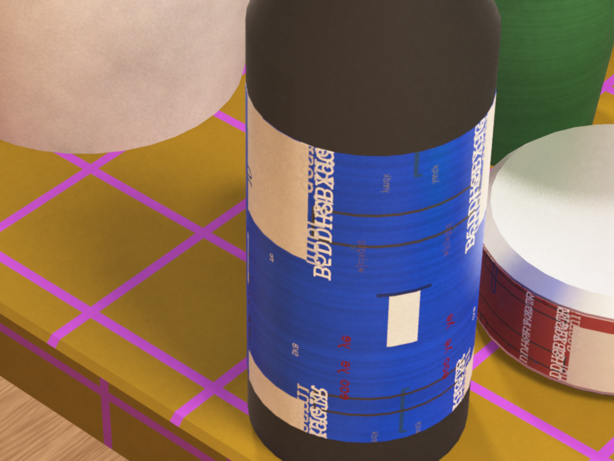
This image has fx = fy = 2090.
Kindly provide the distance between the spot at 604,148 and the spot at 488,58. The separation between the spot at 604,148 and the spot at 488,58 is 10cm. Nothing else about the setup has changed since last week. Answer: 10cm
